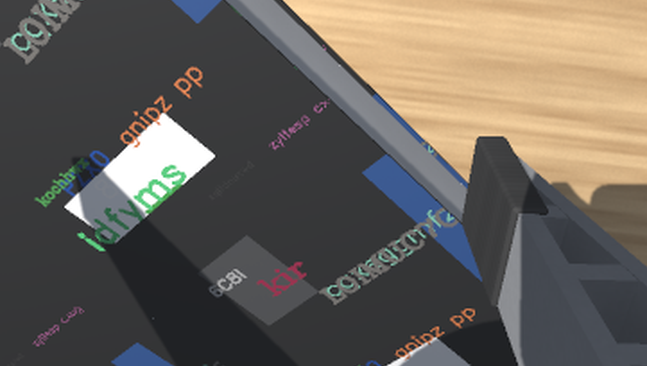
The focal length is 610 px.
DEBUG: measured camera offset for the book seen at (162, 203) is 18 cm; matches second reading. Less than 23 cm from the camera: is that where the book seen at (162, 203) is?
yes
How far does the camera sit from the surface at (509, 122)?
20.8 cm
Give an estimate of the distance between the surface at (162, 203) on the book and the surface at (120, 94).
3.7 cm
